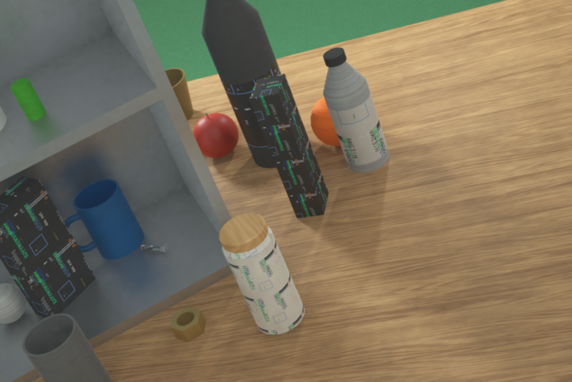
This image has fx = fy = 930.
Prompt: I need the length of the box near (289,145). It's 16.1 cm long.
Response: 16.1 cm

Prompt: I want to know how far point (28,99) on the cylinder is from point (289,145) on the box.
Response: About 26.3 cm

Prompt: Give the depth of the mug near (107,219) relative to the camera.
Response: About 101.1 cm

